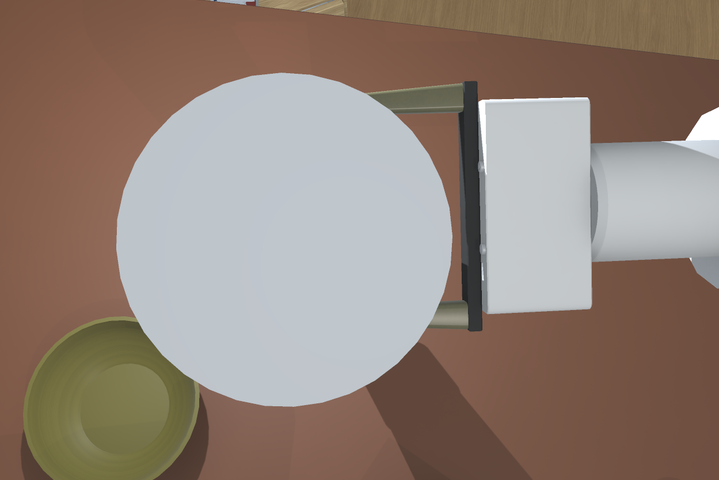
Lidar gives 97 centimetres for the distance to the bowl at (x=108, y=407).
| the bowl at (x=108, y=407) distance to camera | 97 centimetres |
